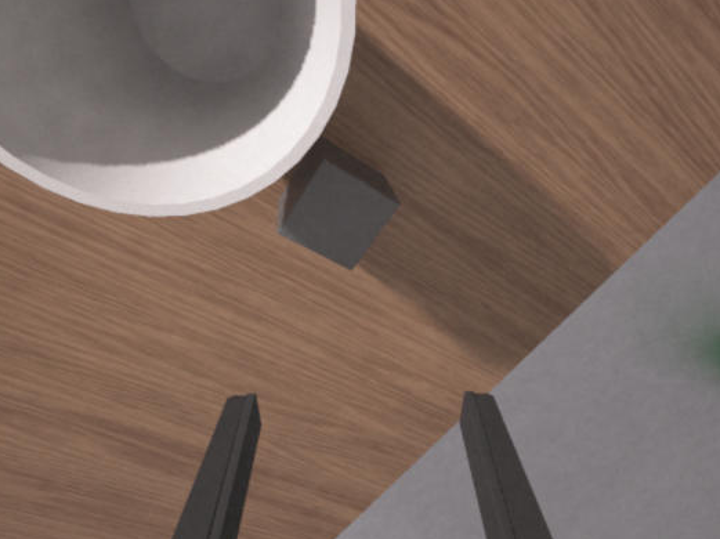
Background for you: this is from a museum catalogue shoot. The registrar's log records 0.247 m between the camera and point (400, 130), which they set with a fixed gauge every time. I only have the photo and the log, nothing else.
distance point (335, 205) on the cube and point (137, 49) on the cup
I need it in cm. roughly 11.1 cm
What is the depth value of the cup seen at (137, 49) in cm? roughly 19.4 cm
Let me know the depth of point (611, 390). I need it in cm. roughly 174.1 cm
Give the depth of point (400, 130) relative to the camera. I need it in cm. 24.7 cm
